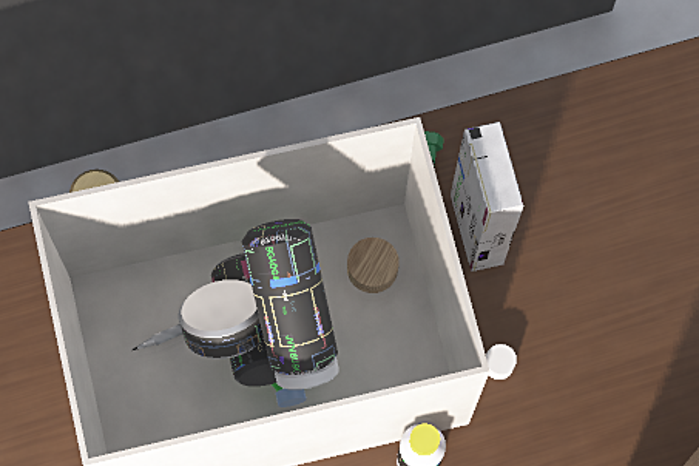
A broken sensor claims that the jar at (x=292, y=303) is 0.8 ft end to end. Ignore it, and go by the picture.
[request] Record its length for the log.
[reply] 0.5 ft
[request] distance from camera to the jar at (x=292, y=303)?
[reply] 4.9 ft
